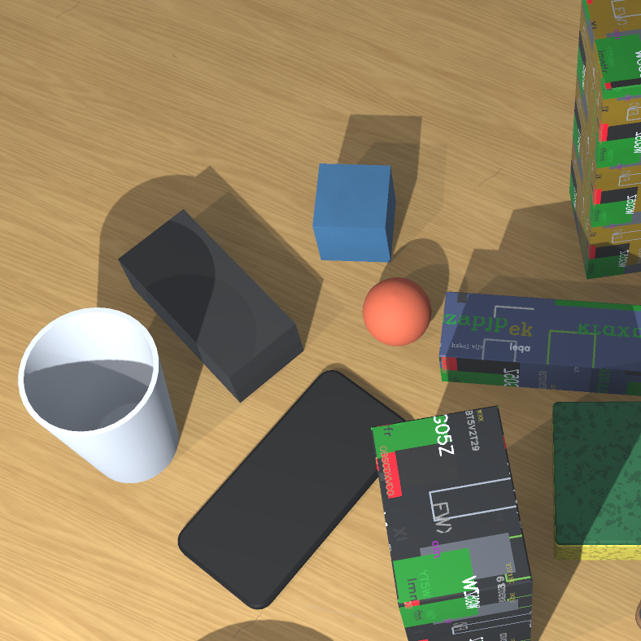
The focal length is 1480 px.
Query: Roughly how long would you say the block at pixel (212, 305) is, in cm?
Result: 11.7
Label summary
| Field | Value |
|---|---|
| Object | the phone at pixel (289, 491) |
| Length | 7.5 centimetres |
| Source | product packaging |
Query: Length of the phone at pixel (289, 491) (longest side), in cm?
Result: 7.5
